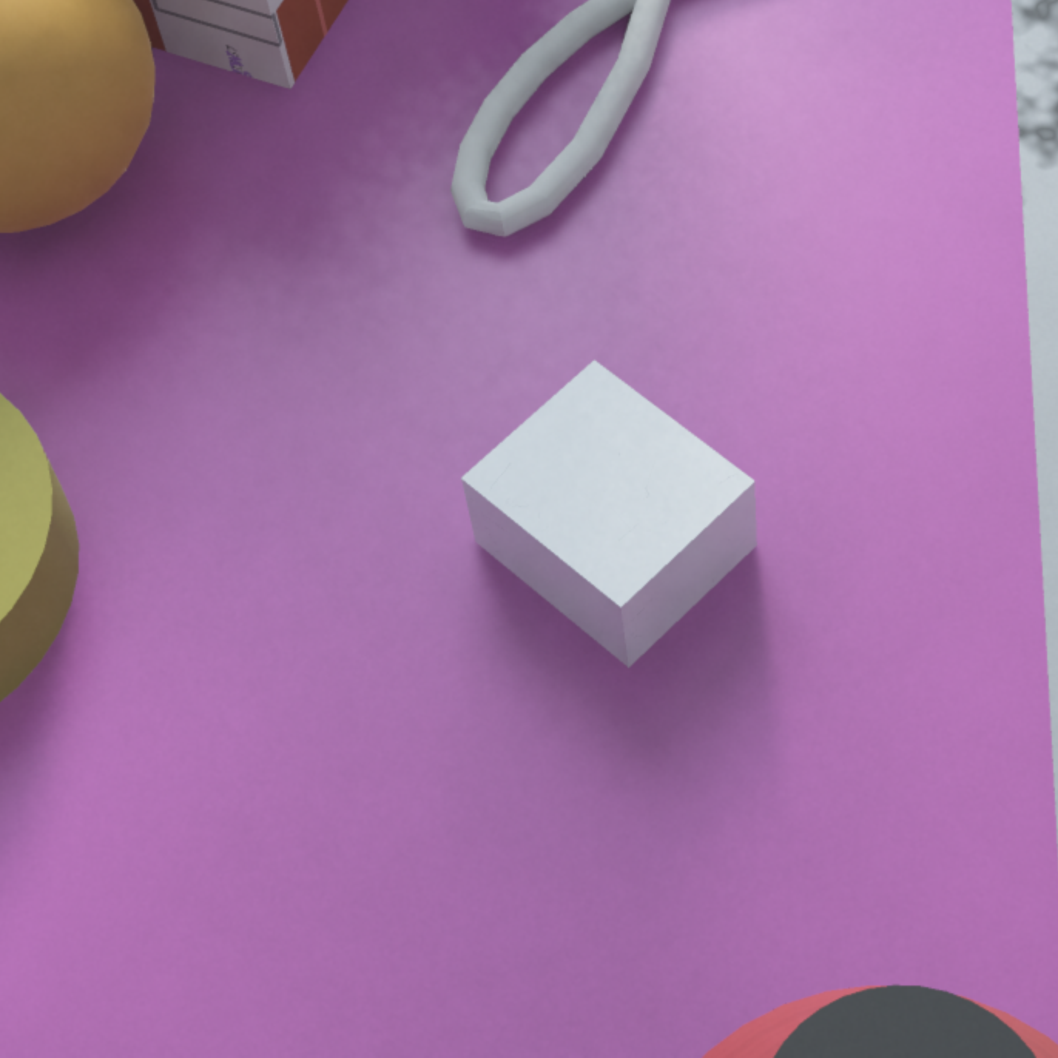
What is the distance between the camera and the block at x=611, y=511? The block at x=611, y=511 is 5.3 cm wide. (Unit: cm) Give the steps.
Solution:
Actual size = 5.3 cm (as stated)
Edge pixels: (517, 431), (709, 588)
Apparent size = sqrt((709 - 517)**2 + (588 - 431)**2) = 248 px
Focal length ~ 2450 px
Distance from the camera = focal length * actual size / apparent size = 2450 * 5.3 / 248 = 52.4 cm
